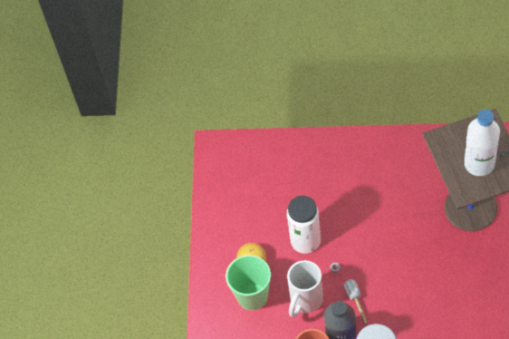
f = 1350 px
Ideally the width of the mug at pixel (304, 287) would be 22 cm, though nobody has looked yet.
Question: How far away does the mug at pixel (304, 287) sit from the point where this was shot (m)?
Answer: 2.81

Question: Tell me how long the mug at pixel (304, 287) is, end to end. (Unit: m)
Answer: 0.11

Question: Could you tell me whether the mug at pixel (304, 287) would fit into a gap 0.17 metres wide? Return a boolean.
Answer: True

